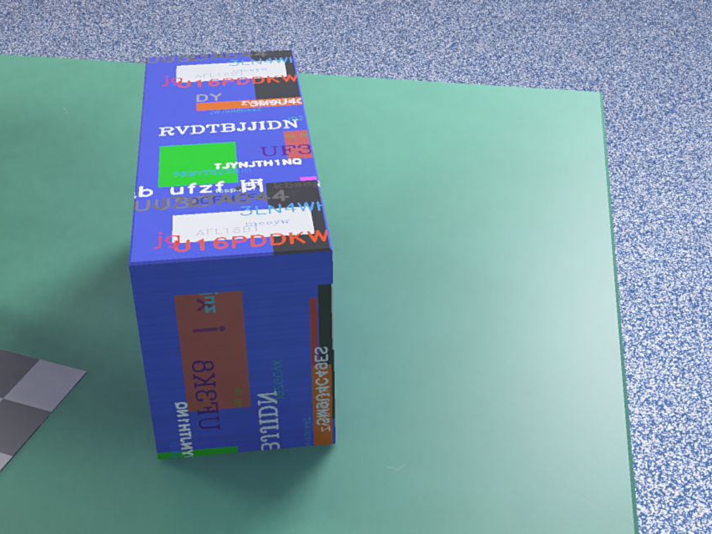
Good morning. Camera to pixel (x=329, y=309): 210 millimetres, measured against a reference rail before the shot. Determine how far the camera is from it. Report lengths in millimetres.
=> 210
